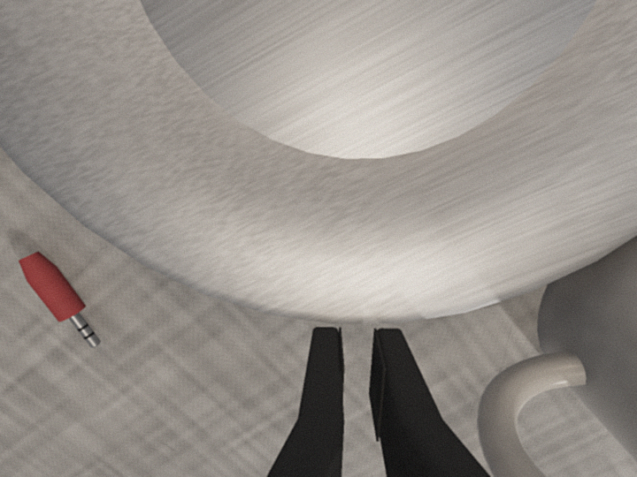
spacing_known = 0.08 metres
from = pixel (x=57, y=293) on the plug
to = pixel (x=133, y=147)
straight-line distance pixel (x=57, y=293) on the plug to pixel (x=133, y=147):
0.08 metres
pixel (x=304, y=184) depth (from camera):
0.14 metres
